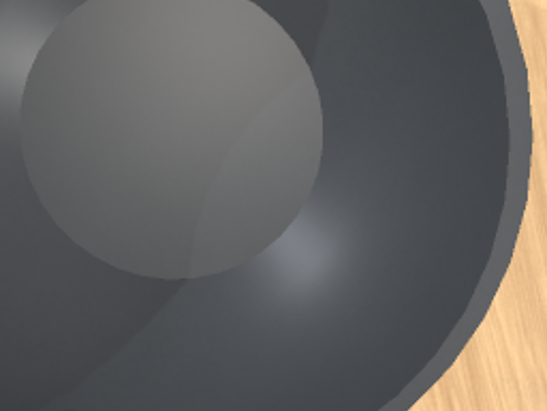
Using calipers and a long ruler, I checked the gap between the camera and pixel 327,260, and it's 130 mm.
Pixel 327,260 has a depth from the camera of 130 mm.
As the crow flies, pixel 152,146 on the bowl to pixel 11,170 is 25 mm.
